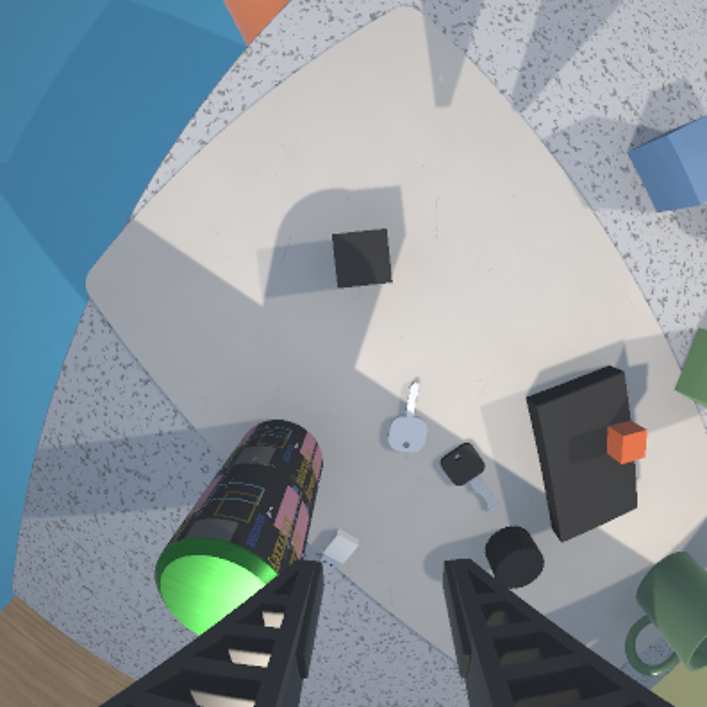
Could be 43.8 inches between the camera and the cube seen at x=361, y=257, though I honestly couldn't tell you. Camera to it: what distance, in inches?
8.2 inches.

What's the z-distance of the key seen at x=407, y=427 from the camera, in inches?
9.8 inches.

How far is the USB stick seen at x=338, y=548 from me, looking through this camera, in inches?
10.3 inches.

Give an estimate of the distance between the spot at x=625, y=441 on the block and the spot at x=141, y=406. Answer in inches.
12.1 inches.

